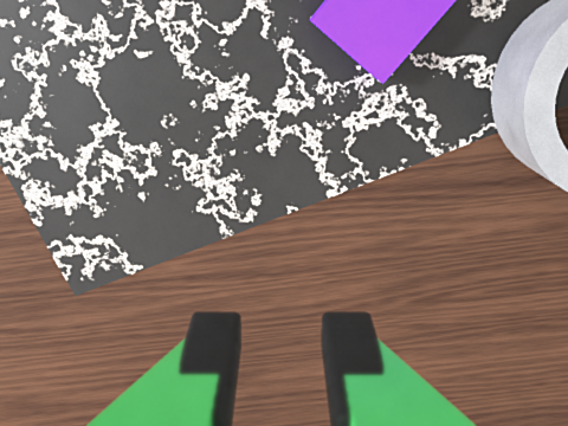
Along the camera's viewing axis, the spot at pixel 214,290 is 37.9 cm out.
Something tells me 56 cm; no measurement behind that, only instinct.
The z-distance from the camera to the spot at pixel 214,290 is 37.9 cm.
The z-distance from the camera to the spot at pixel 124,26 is 32.8 cm.
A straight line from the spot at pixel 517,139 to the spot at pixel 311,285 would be 14.7 cm long.
